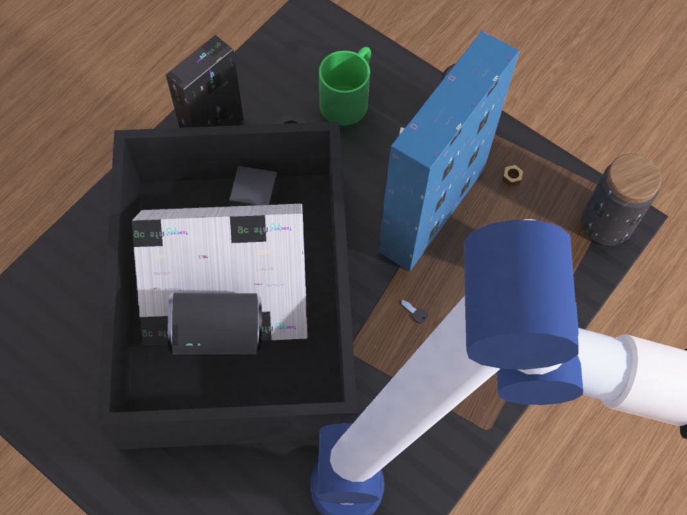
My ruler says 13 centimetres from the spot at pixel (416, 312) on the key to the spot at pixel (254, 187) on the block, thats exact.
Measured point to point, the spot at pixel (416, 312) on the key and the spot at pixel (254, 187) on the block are 13 centimetres apart.
